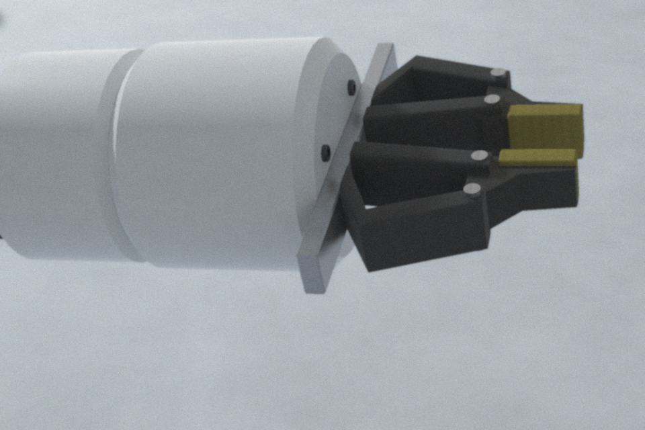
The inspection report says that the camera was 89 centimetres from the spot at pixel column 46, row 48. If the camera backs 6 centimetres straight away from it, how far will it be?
95 centimetres

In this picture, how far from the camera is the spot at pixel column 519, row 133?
37.9 centimetres

